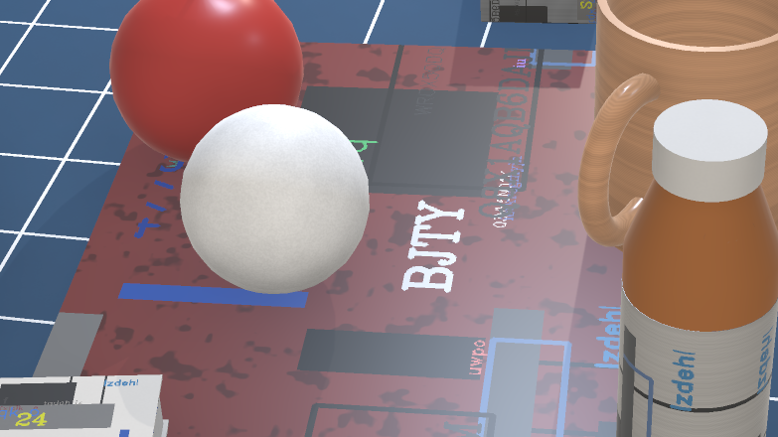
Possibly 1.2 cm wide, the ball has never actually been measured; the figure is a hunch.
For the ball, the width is 6.3 cm.
